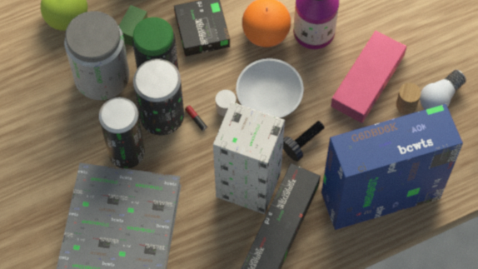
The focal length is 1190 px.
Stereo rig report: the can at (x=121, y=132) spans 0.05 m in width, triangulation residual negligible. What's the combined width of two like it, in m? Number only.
0.1
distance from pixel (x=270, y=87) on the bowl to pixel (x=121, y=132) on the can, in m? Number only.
0.27
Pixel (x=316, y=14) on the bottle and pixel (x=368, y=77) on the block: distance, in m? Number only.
0.12
